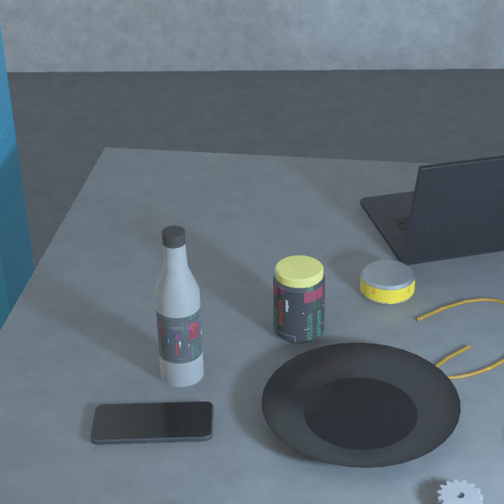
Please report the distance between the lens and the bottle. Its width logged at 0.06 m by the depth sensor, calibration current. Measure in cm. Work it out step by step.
Real size ≈ 6.0 cm (your figure)
Opposite edges: (155, 307), (200, 305)
Apparent size = √((200 − 155)² + (307 − 305)²) = 45 px
Focal length ≈ 1130 px
Depth = focal length × real size / apparent size = 1130 × 6.0 / 45 = 150.7 cm
